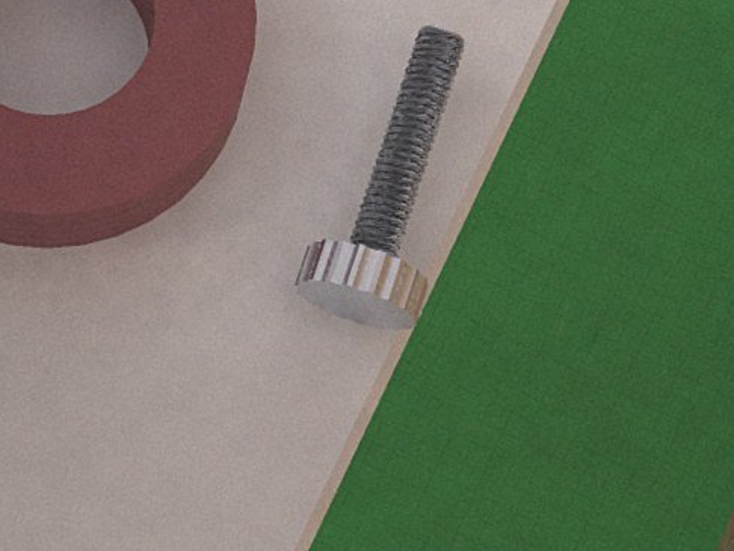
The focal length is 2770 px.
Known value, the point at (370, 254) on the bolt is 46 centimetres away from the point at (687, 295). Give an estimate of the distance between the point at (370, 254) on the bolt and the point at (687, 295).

46 centimetres.

